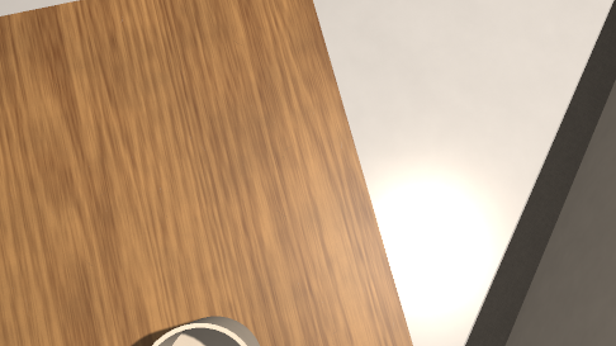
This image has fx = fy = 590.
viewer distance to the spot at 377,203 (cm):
50.5
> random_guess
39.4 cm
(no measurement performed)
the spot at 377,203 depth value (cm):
50.5
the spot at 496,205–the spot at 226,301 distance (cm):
24.3
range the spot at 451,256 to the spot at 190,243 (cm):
21.9
